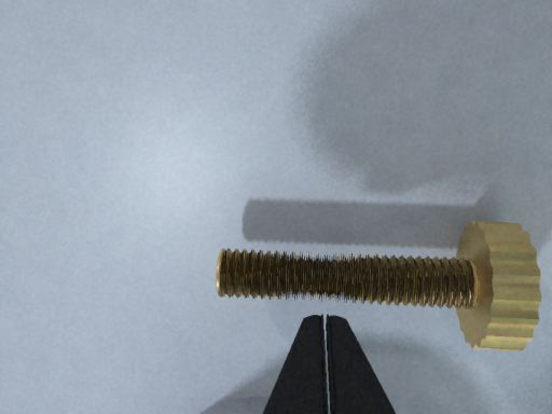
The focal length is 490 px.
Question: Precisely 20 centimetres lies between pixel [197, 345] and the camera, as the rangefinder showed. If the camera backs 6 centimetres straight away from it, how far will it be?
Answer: That would be 26 centimetres.

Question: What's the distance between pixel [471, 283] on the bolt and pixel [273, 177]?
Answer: It comes to 7 centimetres.

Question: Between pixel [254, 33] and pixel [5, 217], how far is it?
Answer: Straight line: 11 centimetres.

